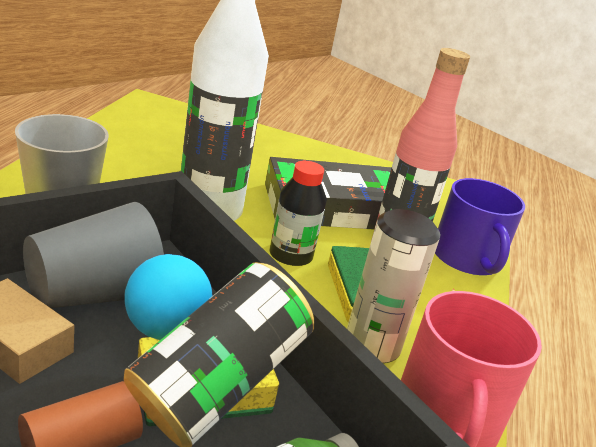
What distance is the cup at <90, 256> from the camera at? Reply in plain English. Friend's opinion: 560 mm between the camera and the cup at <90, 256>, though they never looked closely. The distance from the camera to the cup at <90, 256> is 559 mm.
